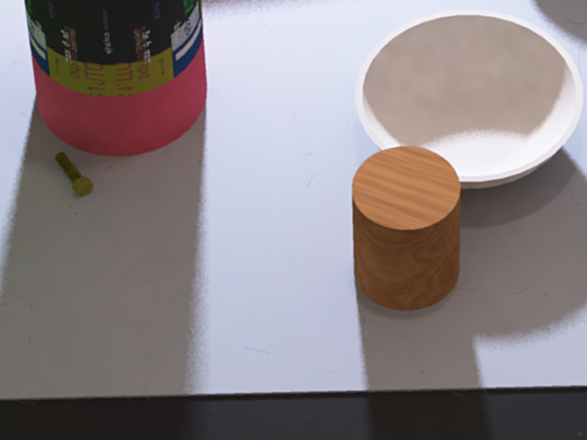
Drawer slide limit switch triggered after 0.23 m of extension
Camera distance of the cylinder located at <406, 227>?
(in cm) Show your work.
True size ≈ 4.5 cm
Edges: (352, 227), (459, 227)
Apparent size = 459 - 352 = 107 px
Focal length ≈ 3590 px
Distance = focal length × true size / apparent size = 3590 × 4.5 / 107 = 151.0 cm
